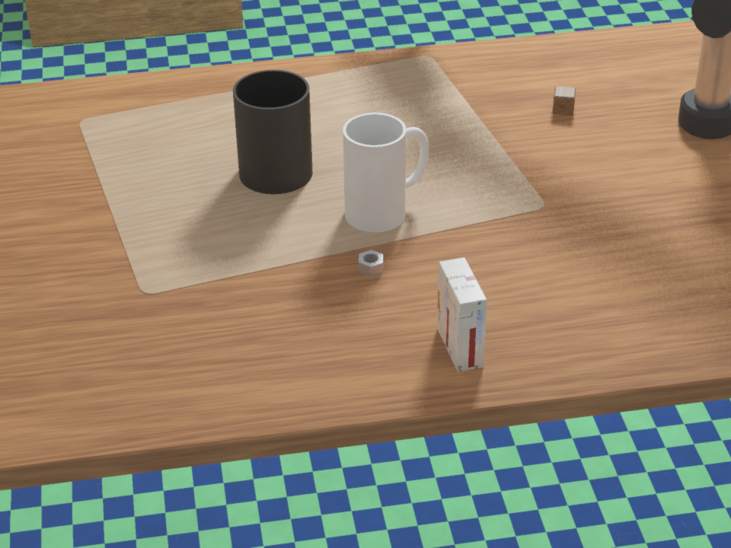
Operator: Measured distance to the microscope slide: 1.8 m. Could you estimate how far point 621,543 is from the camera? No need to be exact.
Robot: 2.5 m
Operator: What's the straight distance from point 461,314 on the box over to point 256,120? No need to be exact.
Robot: 0.4 m
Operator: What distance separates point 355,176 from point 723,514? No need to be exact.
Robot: 1.3 m
